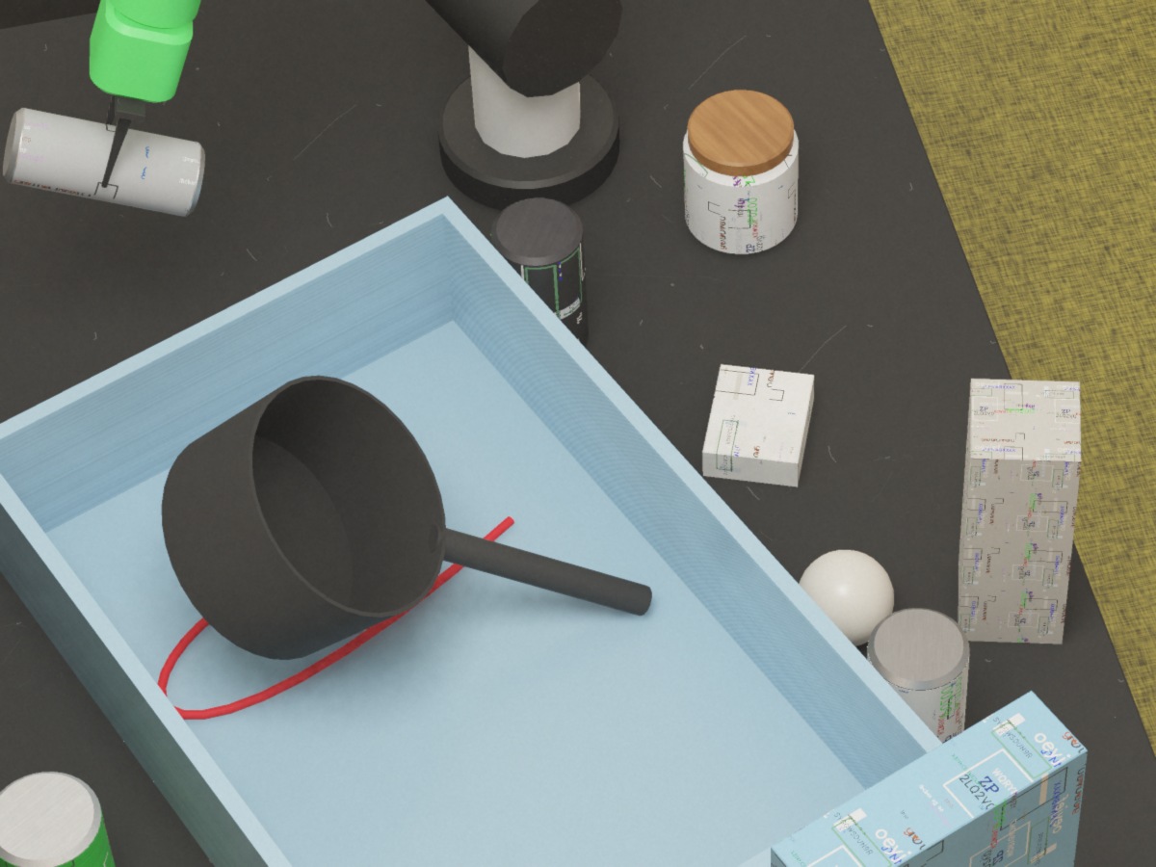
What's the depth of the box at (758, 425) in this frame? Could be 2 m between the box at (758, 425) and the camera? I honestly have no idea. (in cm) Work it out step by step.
True size ≈ 7.1 cm
Opposite edges: (709, 419), (808, 431)
Size in pixels = √((808 - 709)² + (431 - 419)²) = 100 px
Focal length ≈ 3710 px
Distance from the camera = focal length × true size / size in pixels = 3710 × 7.1 / 100 = 263.4 cm
